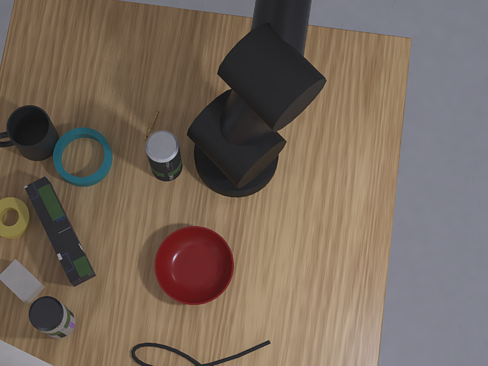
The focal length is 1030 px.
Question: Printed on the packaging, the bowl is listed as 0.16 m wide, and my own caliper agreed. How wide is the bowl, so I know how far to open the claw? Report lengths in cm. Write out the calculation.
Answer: Actual span ≈ 16.0 cm (given)
No estimate is needed, so the answer is 16.0 cm.
